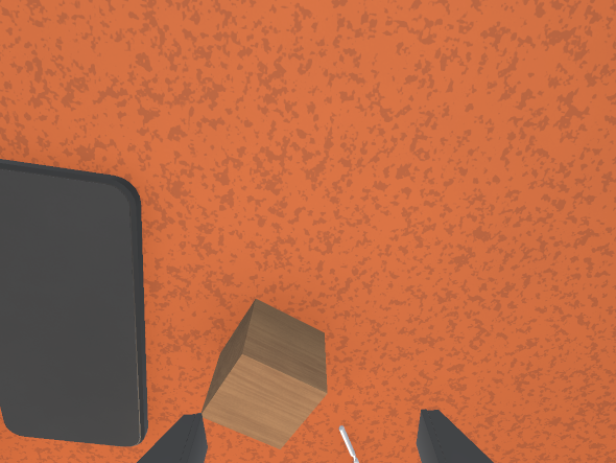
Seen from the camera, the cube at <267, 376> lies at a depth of 14.9 cm.
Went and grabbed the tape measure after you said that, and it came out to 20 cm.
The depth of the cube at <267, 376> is 20 cm.
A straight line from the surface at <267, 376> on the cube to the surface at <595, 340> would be 22.2 cm long.
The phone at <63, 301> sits 23.1 cm from the camera.
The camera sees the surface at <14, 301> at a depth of 23.1 cm.
